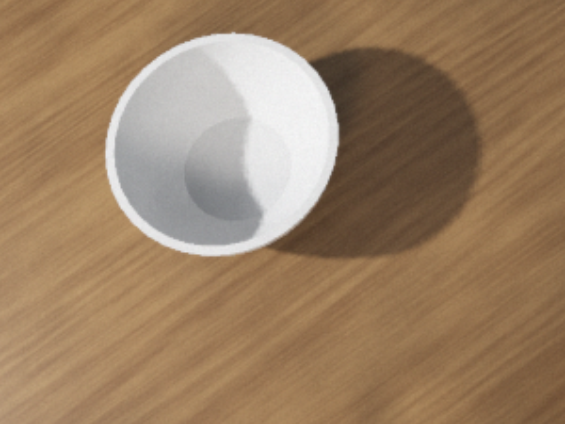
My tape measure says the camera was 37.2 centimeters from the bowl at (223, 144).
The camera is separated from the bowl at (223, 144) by 37.2 centimeters.
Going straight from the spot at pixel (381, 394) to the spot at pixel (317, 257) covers 6.9 centimeters.
